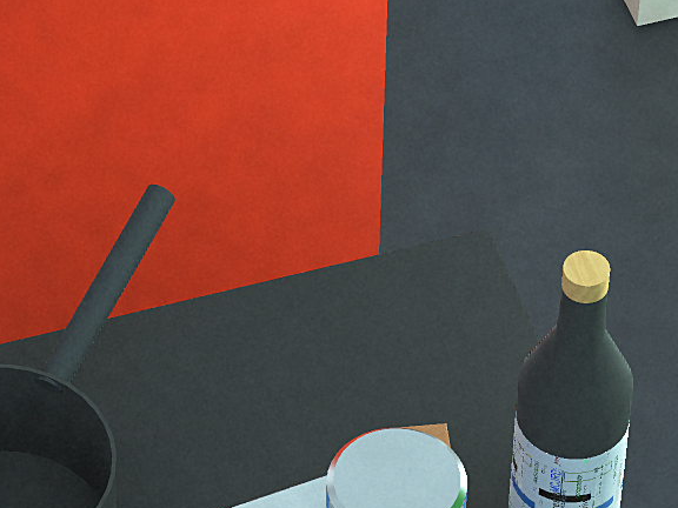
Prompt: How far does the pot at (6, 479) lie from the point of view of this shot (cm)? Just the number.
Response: 287

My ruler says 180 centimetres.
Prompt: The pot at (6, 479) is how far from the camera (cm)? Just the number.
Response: 180

